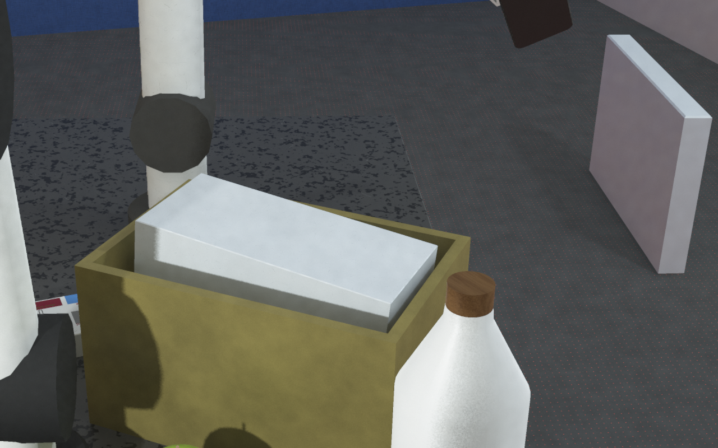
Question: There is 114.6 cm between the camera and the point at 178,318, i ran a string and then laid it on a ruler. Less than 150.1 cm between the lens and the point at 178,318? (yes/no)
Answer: Yes.

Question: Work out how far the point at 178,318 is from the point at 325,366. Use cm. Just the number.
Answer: 16.1

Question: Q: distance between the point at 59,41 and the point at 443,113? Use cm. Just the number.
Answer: 175.5

